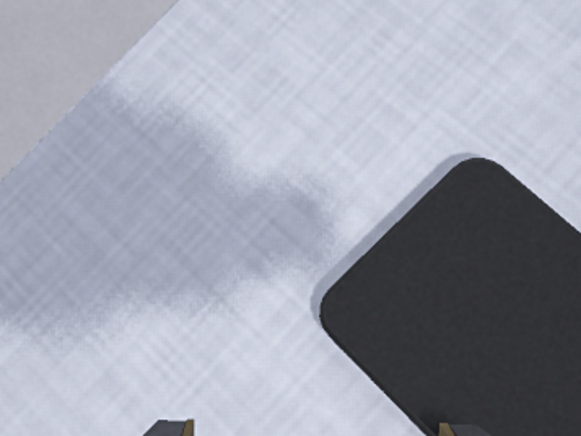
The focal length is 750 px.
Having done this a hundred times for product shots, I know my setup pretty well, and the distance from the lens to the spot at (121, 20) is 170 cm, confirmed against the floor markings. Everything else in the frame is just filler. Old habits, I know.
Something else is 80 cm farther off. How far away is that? 250 cm
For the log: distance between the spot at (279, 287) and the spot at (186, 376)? ~5 cm
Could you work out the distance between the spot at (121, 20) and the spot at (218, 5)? ~145 cm
